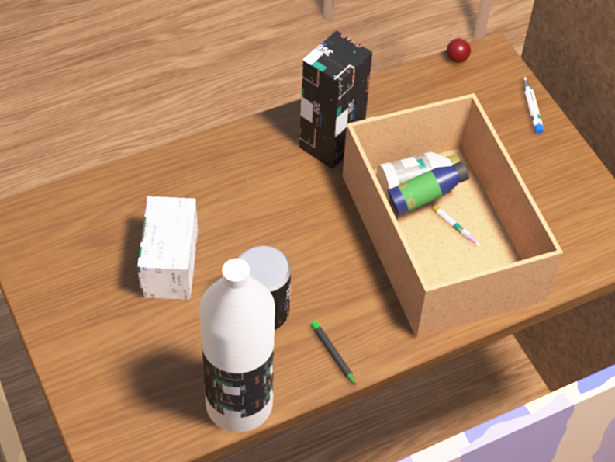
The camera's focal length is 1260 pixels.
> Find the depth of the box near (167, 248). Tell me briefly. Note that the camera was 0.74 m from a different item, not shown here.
The box near (167, 248) has a depth from the camera of 1.73 m.
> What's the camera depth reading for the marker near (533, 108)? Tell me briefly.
Along the camera's viewing axis, the marker near (533, 108) is 1.98 m out.
